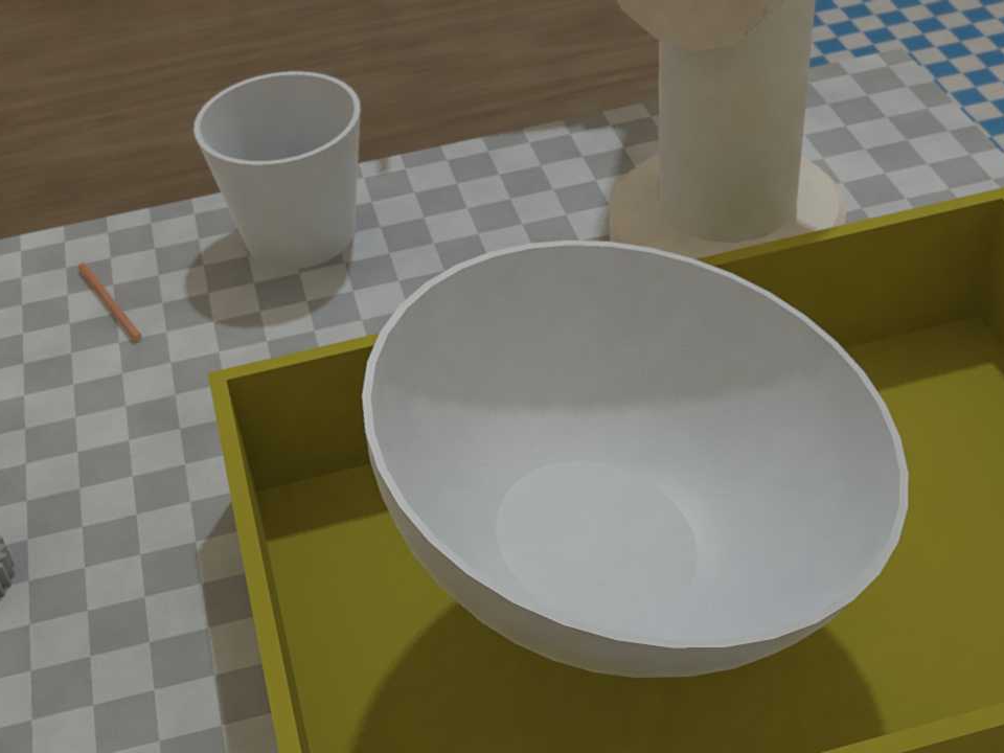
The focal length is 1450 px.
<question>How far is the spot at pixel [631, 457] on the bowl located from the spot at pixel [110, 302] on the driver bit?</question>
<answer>330 millimetres.</answer>
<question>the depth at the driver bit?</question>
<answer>791 millimetres.</answer>
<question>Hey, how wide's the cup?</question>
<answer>78 millimetres.</answer>
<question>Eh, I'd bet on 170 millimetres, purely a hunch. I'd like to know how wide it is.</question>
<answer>78 millimetres.</answer>
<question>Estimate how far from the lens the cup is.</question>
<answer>758 millimetres.</answer>
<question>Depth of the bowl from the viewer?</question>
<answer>599 millimetres.</answer>
